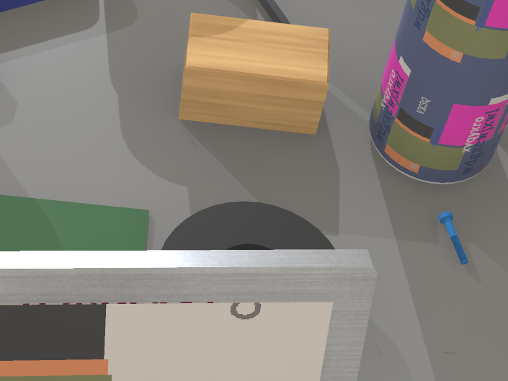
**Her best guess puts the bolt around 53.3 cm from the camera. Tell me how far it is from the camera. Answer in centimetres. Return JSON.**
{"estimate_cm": 54.3}

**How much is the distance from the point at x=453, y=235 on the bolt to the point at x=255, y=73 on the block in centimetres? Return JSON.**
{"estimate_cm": 10.1}

